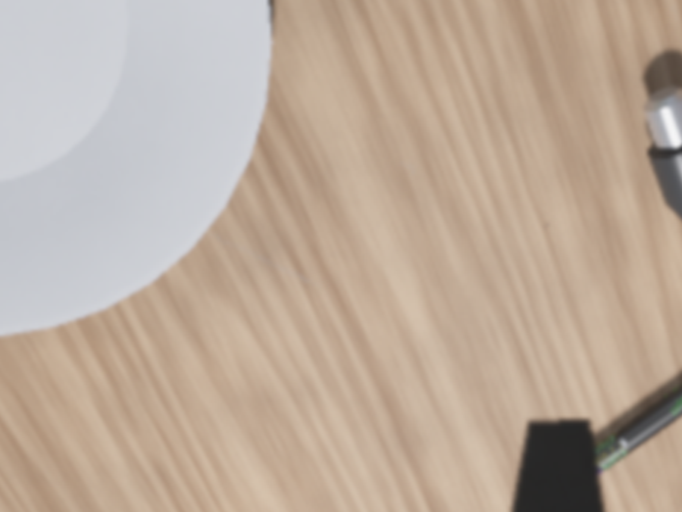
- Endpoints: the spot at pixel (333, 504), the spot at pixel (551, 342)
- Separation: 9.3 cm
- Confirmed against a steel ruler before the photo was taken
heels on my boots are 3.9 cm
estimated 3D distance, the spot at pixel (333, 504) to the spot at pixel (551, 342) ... 9.3 cm
